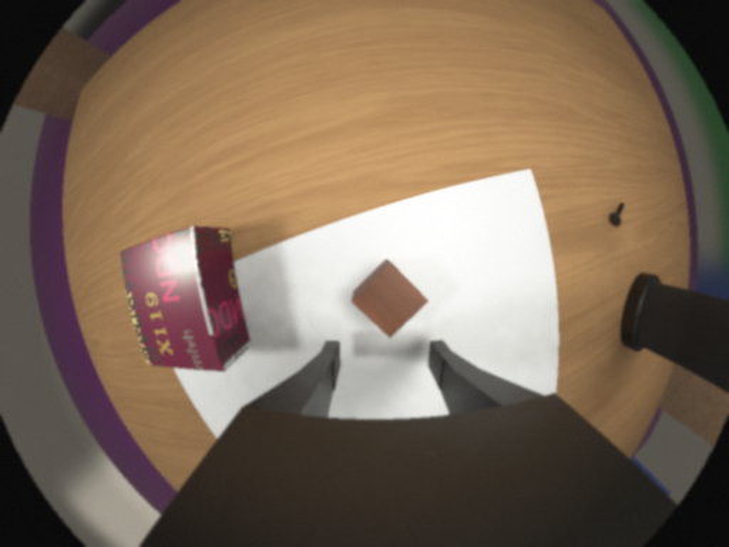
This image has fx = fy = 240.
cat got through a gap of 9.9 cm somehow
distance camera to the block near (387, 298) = 11.6 cm
